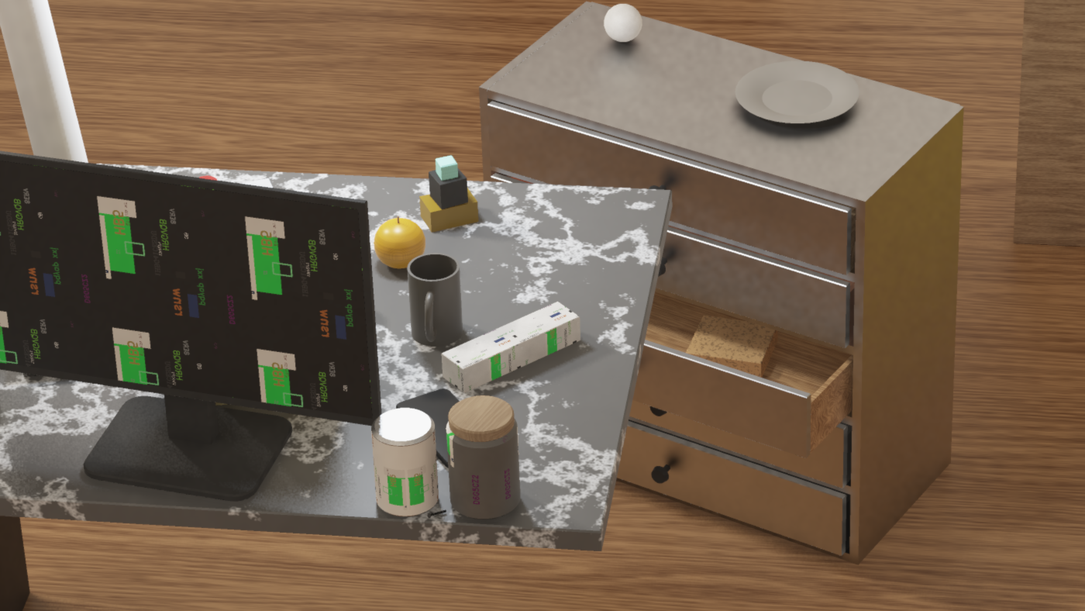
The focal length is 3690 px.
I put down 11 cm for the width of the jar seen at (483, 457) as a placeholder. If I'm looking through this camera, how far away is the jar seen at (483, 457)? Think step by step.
Physical size ≈ 8.1 cm
Edges: (448, 459), (518, 456)
Size in pixels = √((518 − 448)² + (459 − 456)²) = 70 px
Distance from the camera = focal length × physical size / size in pixels = 3690 × 8.1 / 70 = 427.0 cm
